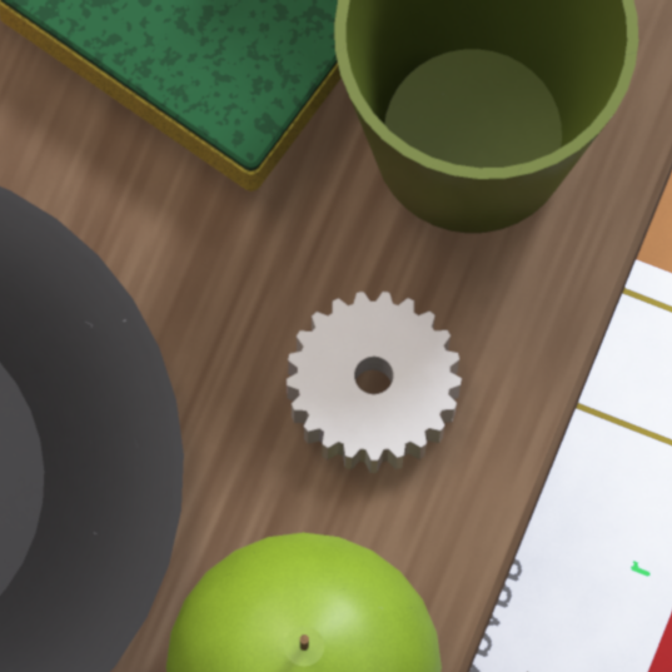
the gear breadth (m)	0.05
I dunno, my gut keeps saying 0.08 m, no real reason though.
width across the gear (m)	0.05
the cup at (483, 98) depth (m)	1.35
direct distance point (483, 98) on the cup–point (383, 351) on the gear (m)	0.08
